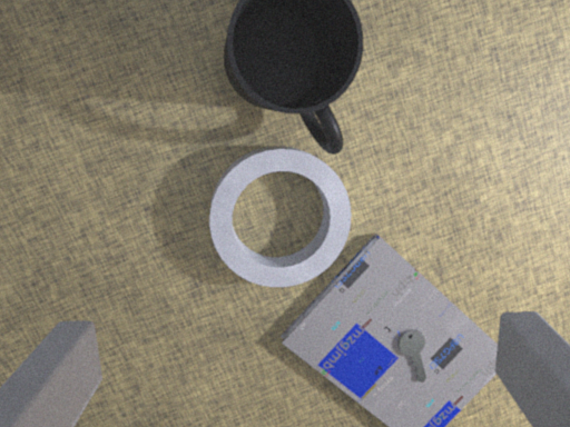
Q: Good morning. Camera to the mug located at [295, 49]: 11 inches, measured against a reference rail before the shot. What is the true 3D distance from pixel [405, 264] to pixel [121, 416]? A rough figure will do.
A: 9 inches
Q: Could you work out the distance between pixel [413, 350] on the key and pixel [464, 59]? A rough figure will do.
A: 8 inches
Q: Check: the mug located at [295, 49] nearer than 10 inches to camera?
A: No
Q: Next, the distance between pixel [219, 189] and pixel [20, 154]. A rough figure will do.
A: 5 inches
